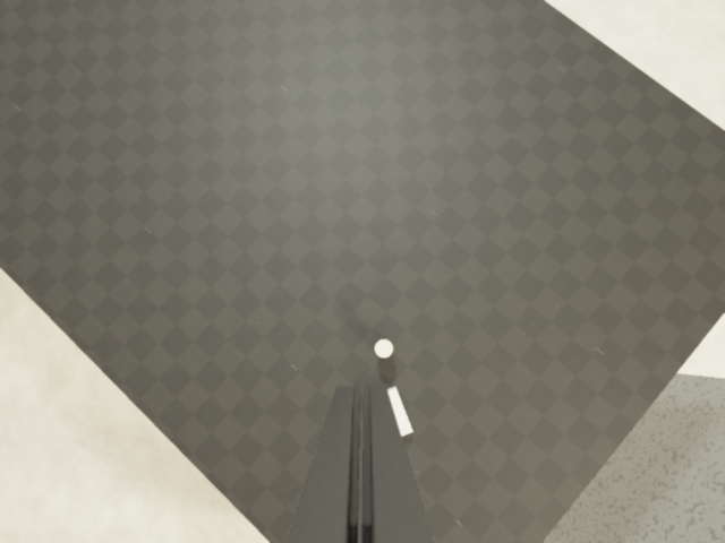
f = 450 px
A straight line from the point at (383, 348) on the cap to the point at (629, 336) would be 0.22 m long.
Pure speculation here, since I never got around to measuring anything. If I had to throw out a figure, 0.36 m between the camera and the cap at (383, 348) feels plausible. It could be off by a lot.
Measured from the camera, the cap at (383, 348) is 0.37 m away.
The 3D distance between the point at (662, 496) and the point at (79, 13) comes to 1.05 m.
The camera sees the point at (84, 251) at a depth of 0.42 m.
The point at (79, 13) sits 0.46 m from the camera.
